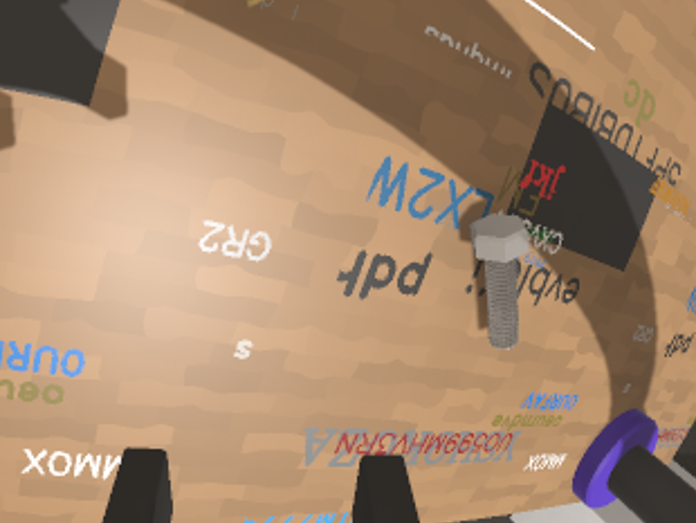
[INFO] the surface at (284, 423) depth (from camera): 26.5 cm
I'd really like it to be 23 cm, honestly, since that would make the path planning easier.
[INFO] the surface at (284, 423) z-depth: 26.5 cm
